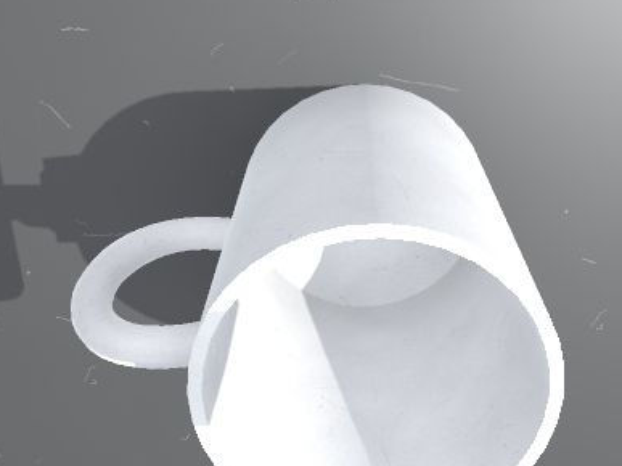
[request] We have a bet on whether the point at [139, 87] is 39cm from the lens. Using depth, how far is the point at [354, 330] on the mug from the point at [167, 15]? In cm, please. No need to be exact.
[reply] approximately 11cm
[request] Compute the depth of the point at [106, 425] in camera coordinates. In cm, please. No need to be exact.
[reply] approximately 31cm
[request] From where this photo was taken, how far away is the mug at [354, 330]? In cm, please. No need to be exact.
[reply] approximately 27cm
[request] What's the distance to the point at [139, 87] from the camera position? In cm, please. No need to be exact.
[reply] approximately 26cm
